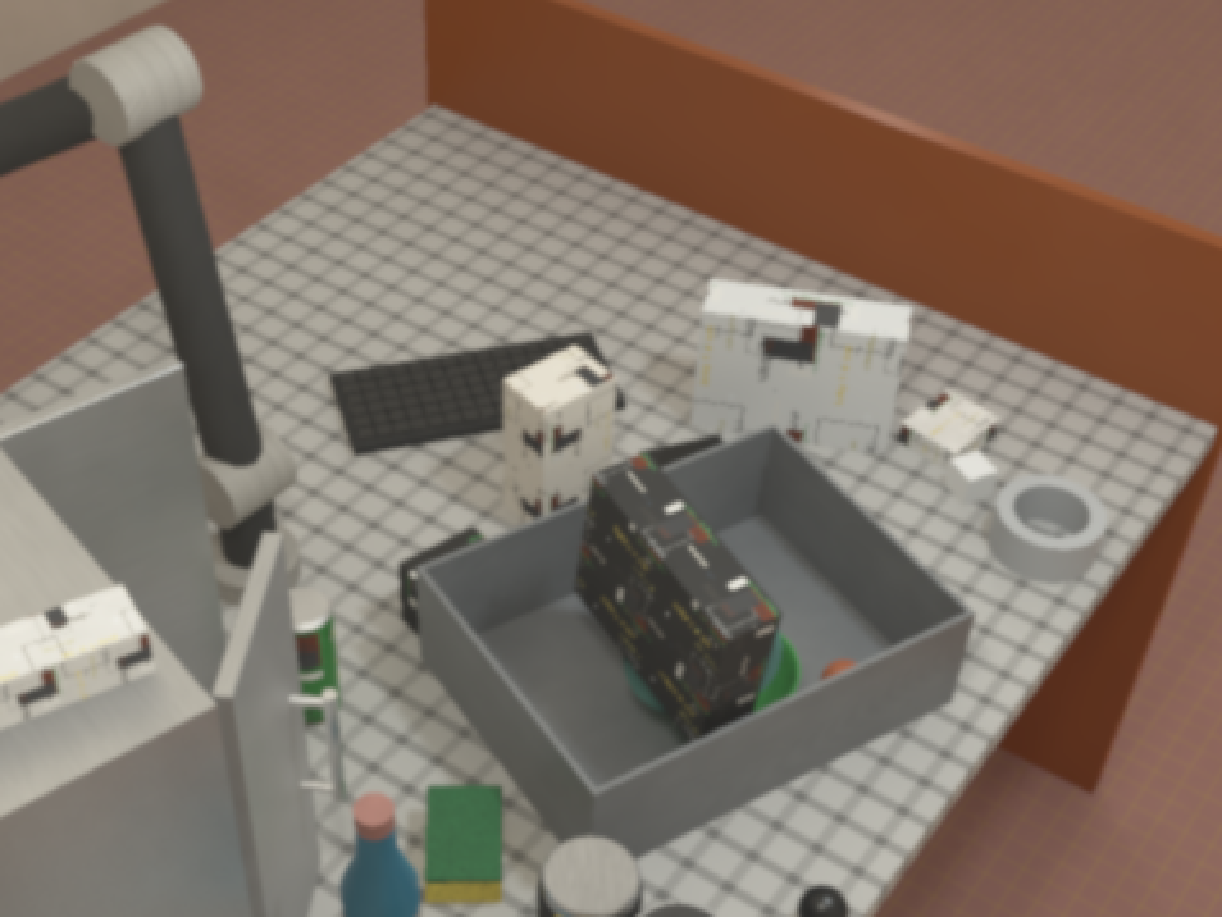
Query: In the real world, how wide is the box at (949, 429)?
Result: roughly 0.08 meters
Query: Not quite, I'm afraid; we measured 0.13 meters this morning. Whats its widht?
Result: 0.13 meters wide.
